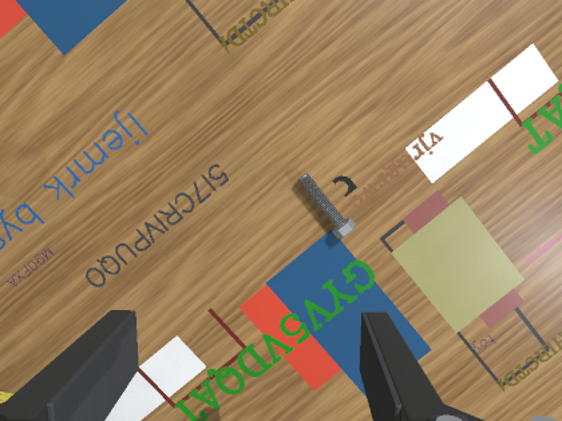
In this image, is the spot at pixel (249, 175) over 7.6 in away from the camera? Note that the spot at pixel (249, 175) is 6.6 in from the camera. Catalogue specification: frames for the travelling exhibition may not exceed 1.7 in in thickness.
no
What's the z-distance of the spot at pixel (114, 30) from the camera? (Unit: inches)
The depth of the spot at pixel (114, 30) is 6.3 in.
